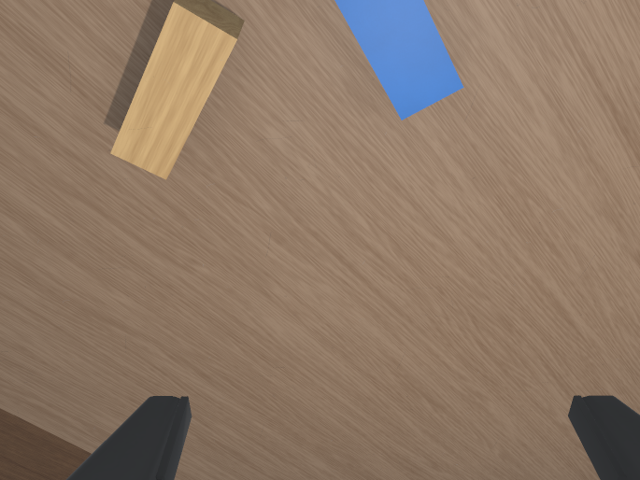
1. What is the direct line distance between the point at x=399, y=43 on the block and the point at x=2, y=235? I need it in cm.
38.9
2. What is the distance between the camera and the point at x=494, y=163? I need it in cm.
44
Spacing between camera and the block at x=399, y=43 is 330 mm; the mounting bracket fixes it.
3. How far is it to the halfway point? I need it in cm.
16.5
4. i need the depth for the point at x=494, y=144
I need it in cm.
40.5
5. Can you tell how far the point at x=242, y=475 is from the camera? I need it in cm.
70.4
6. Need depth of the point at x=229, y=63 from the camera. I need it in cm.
36.7
